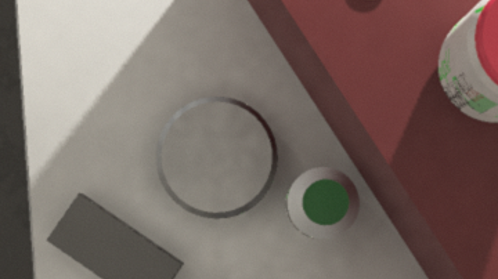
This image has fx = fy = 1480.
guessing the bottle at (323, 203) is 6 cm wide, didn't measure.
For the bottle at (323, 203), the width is 5 cm.
